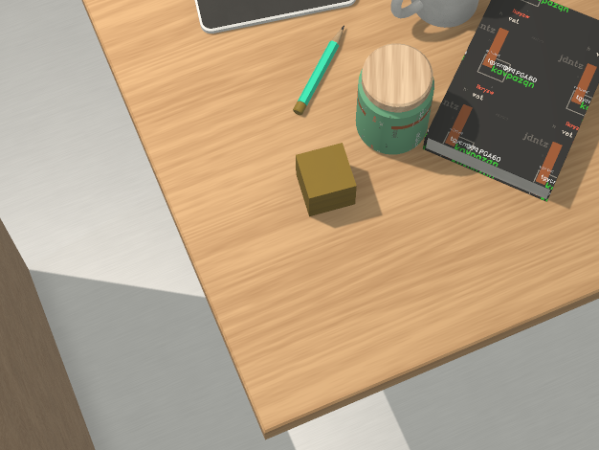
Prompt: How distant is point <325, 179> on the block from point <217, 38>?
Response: about 0.2 metres

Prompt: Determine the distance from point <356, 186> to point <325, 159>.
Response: about 0.04 metres

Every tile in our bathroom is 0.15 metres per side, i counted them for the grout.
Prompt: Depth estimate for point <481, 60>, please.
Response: about 1.35 metres

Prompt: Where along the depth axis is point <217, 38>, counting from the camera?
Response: about 1.39 metres

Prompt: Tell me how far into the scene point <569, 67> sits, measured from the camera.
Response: about 1.34 metres

